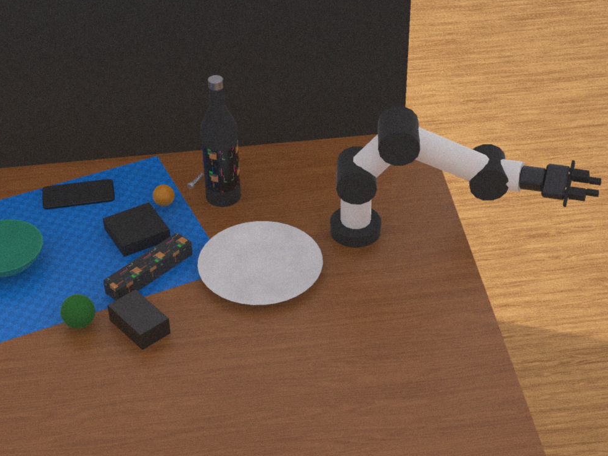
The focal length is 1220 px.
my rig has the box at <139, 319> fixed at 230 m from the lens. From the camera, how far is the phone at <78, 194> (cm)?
265 cm

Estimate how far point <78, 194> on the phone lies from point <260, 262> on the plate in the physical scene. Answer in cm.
46 cm

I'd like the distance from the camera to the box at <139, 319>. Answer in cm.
Roughly 231 cm. The 230 m figure must have the wrong number or unit.

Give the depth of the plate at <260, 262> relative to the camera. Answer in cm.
248 cm

